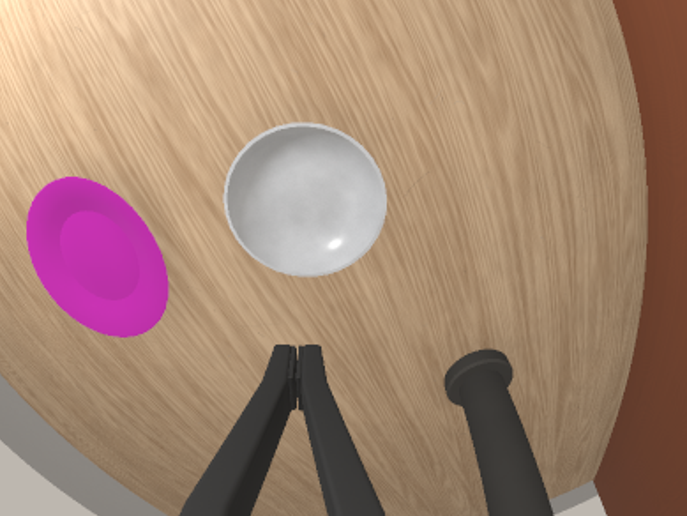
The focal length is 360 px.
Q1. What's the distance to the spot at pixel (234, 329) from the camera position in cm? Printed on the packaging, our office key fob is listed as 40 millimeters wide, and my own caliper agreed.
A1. around 38.3 centimeters

